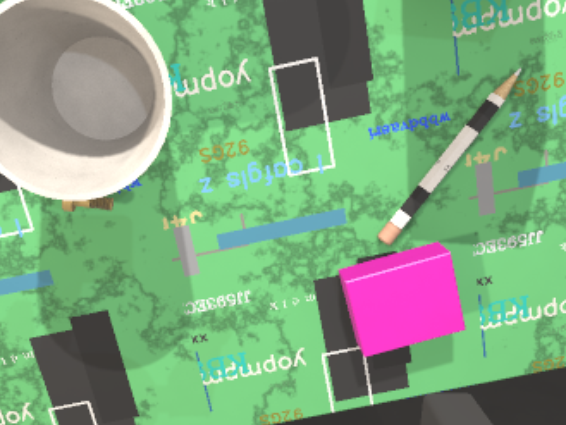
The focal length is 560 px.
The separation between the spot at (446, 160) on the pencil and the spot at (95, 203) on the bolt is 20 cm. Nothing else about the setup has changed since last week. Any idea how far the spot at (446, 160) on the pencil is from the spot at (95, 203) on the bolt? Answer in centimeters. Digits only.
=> 20
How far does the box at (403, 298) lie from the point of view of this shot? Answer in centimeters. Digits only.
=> 33.2
